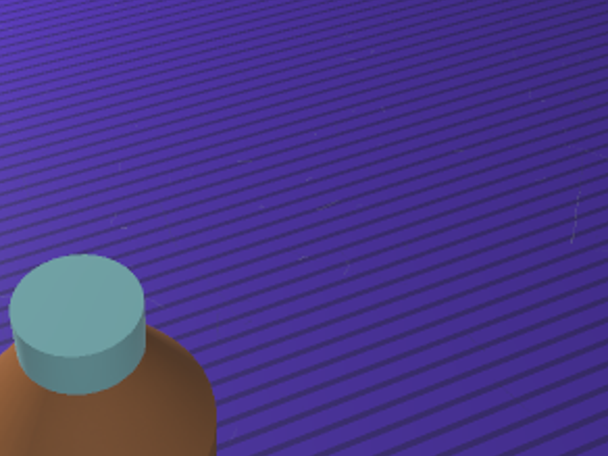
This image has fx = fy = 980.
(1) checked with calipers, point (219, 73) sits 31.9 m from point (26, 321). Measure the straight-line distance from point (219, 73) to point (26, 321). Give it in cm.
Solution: About 31.9 cm, going by the photo. Is 31.9 m a typo?
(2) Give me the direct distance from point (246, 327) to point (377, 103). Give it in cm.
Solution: ~16.3 cm
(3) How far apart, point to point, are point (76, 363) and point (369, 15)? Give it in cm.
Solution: ~39.5 cm
